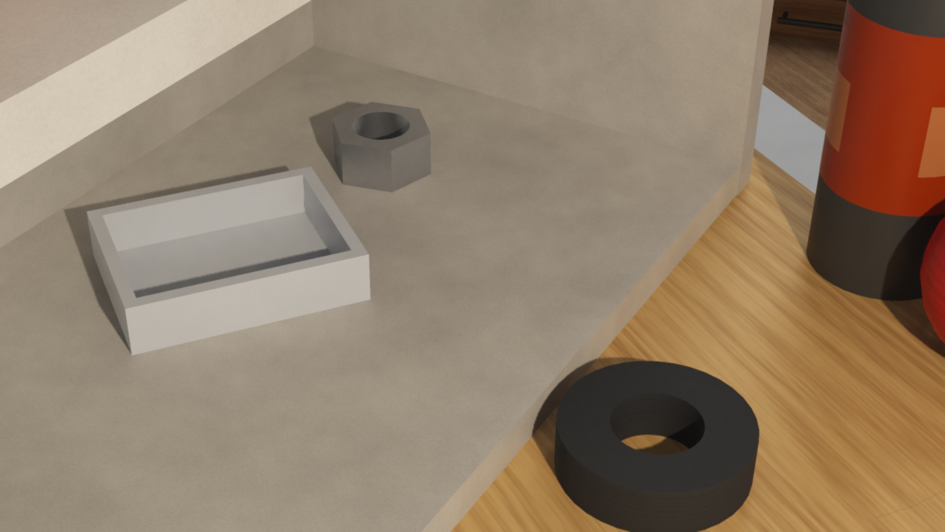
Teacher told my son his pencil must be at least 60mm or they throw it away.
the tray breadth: 94mm.
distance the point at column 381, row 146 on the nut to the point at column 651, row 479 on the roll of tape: 209mm.
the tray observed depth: 588mm.
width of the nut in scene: 41mm.
